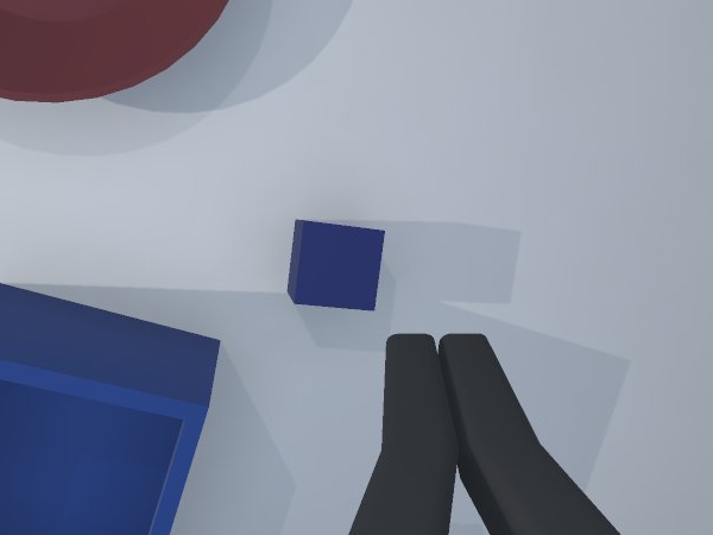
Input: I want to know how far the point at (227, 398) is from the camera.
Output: 227 mm
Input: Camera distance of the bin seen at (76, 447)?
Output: 212 mm
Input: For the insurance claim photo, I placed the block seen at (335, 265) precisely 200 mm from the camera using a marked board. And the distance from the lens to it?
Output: 200 mm
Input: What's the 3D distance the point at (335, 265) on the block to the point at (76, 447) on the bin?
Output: 134 mm
